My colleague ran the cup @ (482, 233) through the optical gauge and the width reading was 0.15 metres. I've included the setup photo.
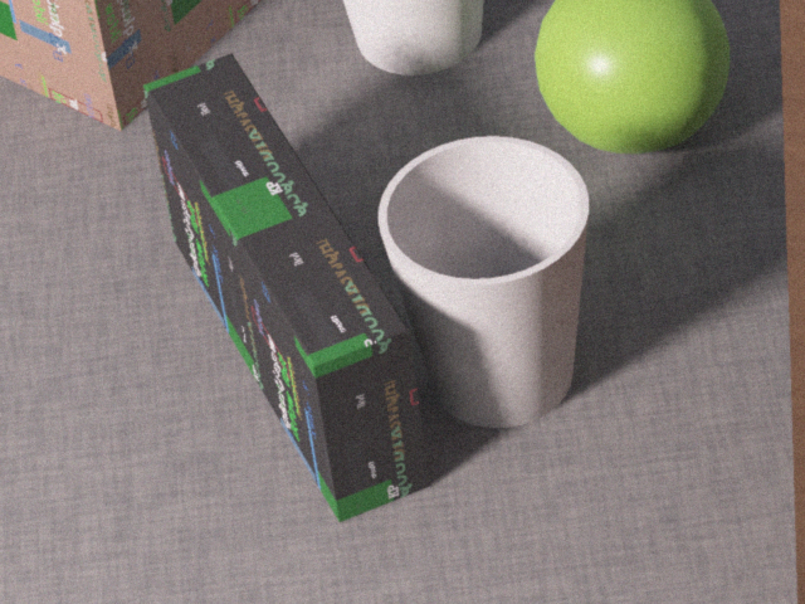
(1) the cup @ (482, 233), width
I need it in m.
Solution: 0.15 metres
